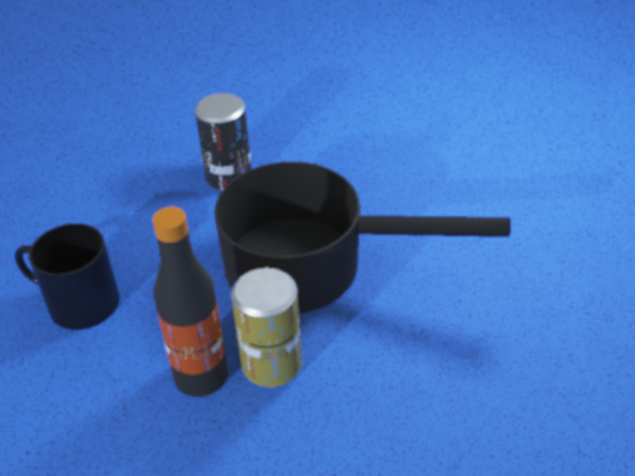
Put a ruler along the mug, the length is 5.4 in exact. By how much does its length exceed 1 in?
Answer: It works out to 4.4 in.
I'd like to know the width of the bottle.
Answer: 2.5 in
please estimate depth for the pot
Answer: 46.7 in.
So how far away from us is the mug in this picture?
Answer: That's 40 in.
